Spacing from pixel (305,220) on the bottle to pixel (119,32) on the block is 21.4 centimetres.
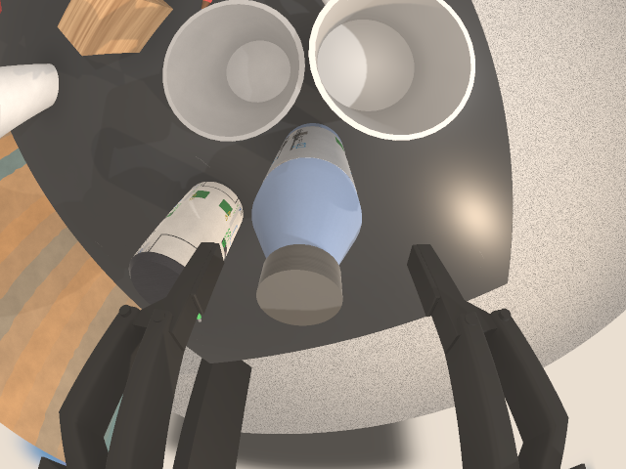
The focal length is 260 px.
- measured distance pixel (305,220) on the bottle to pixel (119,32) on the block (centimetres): 21.4
